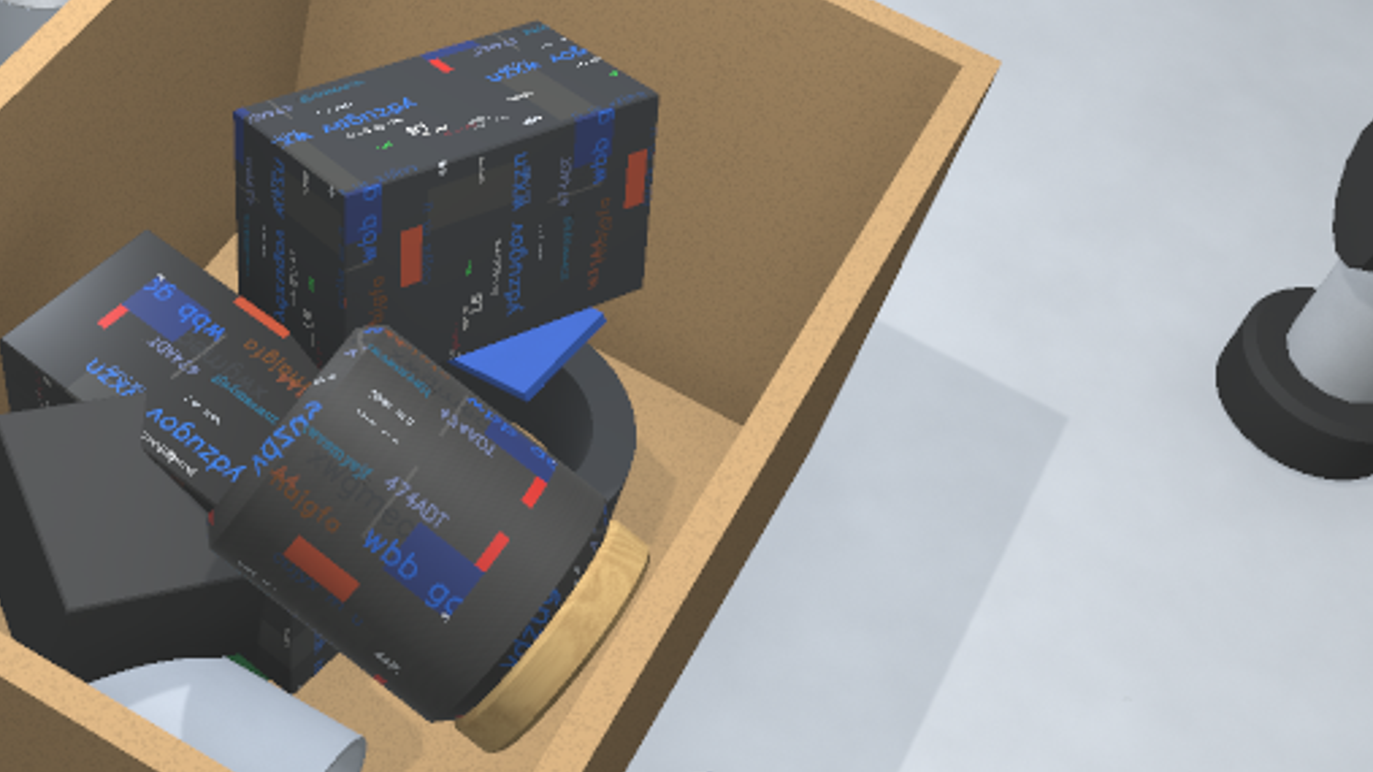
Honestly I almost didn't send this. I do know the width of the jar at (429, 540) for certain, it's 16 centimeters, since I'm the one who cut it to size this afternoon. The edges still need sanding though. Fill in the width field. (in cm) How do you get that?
Real size = 16.0 cm (as stated)
There's nothing to calculate: the width is 16.0 cm.
